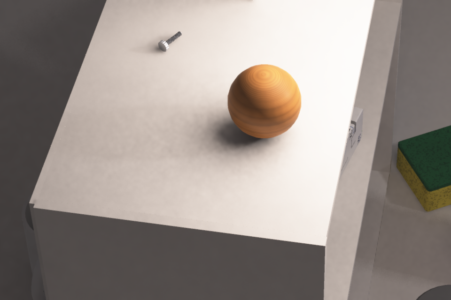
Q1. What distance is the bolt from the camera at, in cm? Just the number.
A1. 95.8

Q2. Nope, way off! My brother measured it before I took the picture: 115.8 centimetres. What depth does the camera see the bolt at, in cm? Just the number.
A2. 115.8

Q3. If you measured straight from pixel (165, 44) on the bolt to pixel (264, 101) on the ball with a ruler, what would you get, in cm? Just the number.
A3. 12.9

